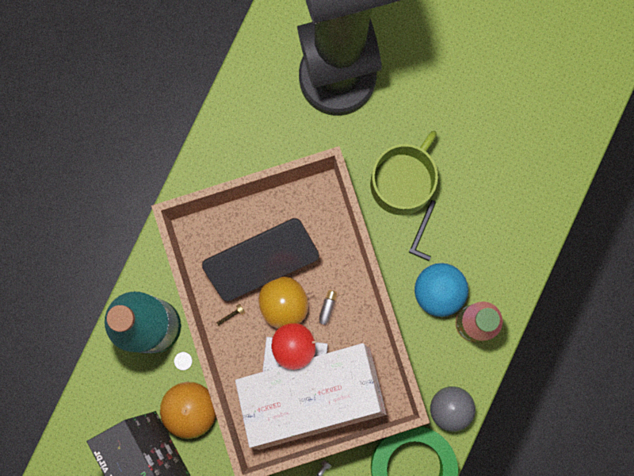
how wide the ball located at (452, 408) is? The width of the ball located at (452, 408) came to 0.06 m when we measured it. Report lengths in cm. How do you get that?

True size ~ 6.0 cm (given)
There's nothing to calculate: the width is 6.0 cm.
